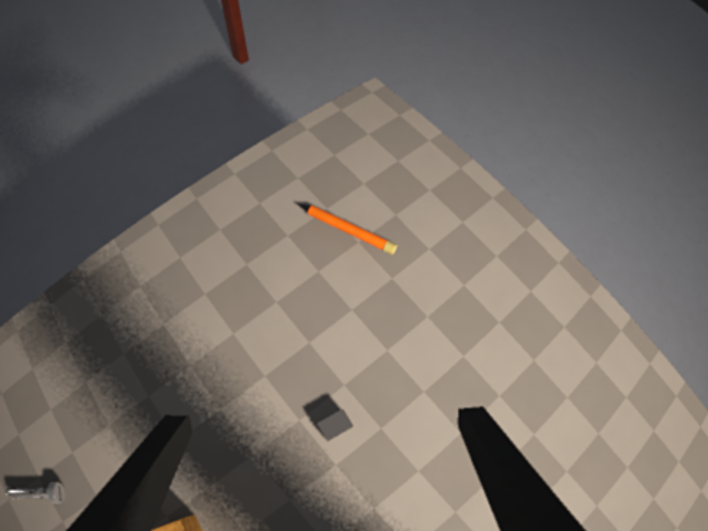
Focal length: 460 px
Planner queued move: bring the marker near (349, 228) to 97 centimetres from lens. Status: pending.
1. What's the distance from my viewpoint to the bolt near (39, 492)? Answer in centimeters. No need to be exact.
34 centimetres
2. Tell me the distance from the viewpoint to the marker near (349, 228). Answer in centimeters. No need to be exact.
48 centimetres
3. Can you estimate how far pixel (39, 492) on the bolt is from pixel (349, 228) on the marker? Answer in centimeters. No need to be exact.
43 centimetres
